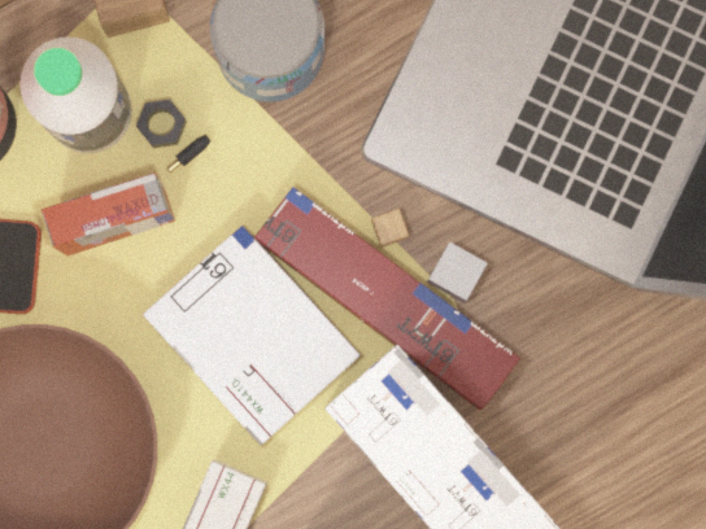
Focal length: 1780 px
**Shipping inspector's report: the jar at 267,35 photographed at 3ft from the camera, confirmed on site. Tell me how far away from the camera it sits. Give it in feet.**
3ft.

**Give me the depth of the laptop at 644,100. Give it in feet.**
3.2ft.

